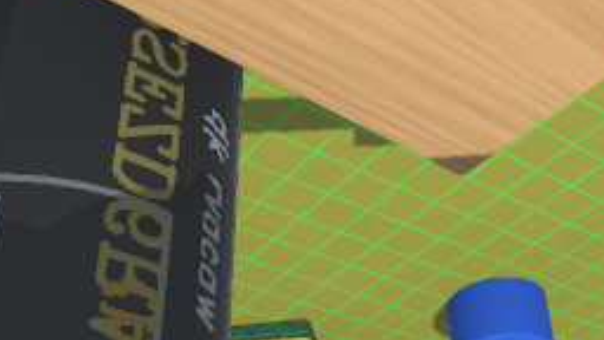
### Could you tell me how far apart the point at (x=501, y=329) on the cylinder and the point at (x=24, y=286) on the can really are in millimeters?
209mm

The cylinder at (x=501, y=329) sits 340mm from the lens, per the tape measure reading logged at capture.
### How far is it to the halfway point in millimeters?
170mm

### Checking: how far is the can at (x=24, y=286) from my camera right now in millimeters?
149mm

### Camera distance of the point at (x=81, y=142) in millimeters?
168mm

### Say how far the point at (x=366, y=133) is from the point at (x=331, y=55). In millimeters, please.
102mm

